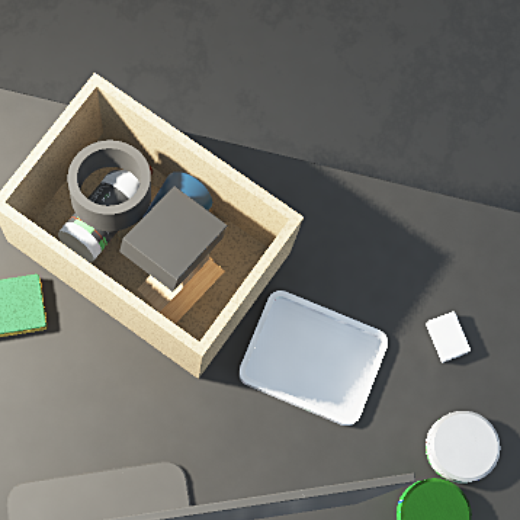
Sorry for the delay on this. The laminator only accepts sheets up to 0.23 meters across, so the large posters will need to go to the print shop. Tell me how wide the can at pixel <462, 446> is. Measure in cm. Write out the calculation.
Distance from the camera ≈ 156.7 cm
Edges: (426, 447), (498, 447)
Apparent size = 498 - 426 = 72 px
Focal length ≈ 1300 px
True size = distance from the camera × apparent size / focal length = 156.7 × 72 / 1300 = 8.7 cm
